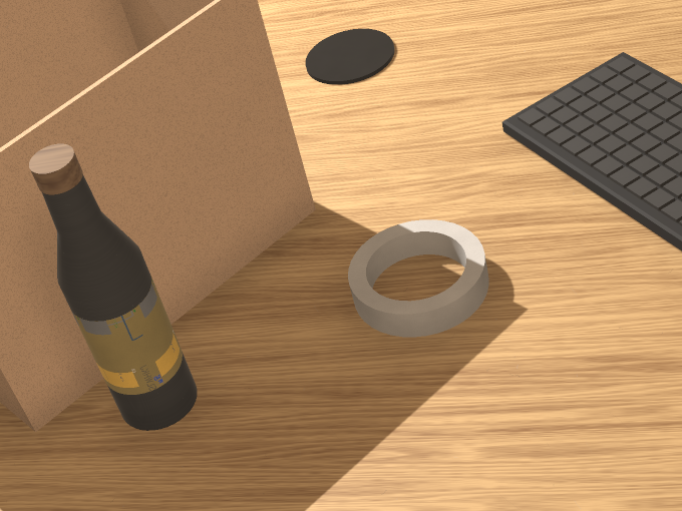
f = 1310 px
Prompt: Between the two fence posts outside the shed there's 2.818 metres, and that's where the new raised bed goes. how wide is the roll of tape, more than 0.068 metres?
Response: yes

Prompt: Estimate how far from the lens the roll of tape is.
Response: The roll of tape sits about 0.945 metres away.

